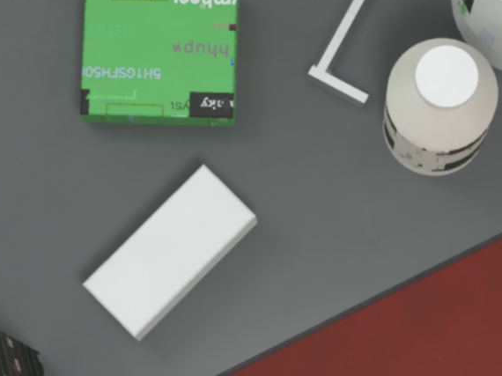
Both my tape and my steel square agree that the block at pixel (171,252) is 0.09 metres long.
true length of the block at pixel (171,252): 0.09 metres.
